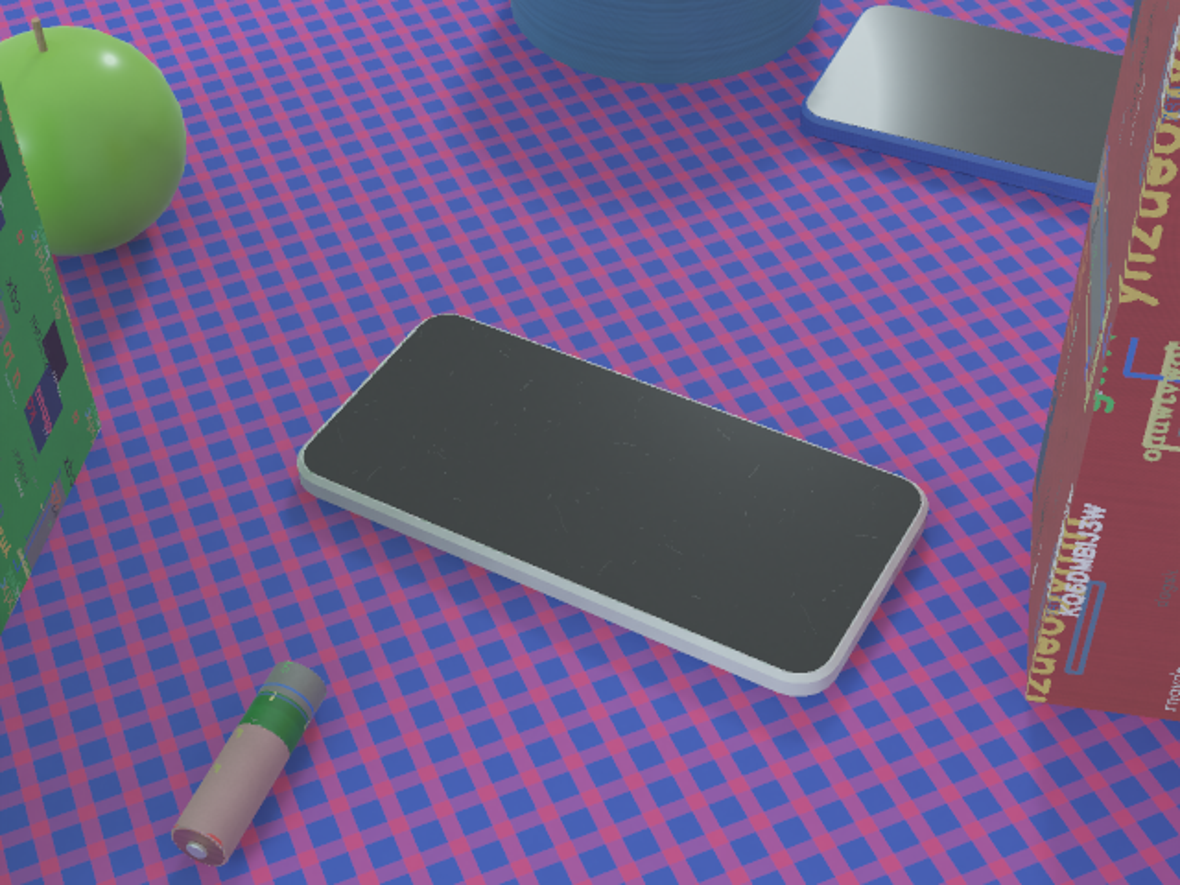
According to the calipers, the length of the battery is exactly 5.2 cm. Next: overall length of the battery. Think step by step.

True span = 5.2 cm (given)
So the length is 5.2 cm.
